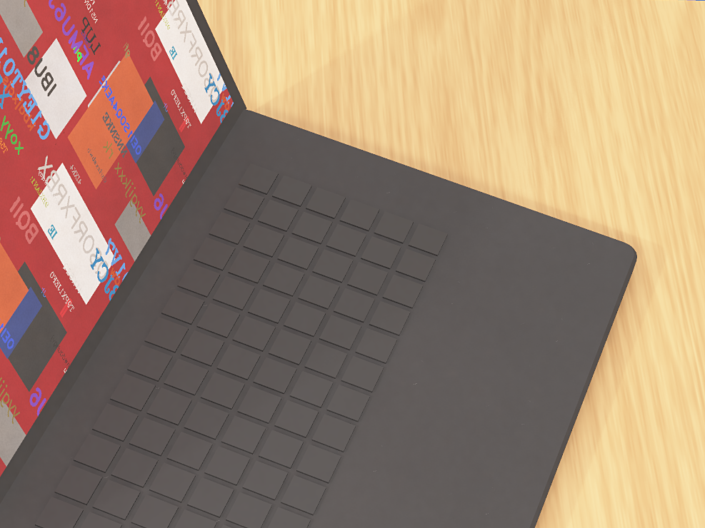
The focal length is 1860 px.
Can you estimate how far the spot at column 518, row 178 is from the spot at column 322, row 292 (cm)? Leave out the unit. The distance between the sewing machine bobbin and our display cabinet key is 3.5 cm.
14.7
